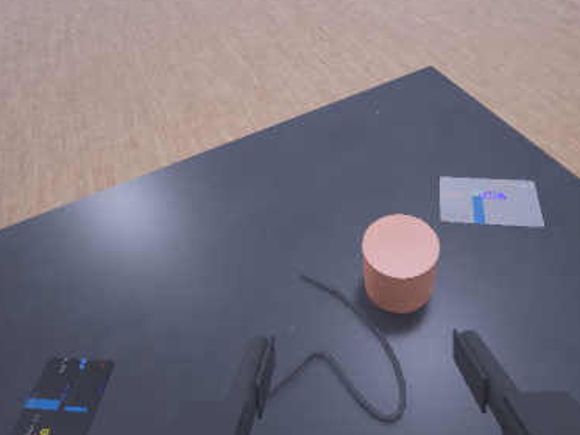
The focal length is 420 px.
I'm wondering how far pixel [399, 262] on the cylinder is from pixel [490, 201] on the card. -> Approximately 140 mm
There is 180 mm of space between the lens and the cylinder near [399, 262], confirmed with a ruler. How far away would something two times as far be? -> 360 mm
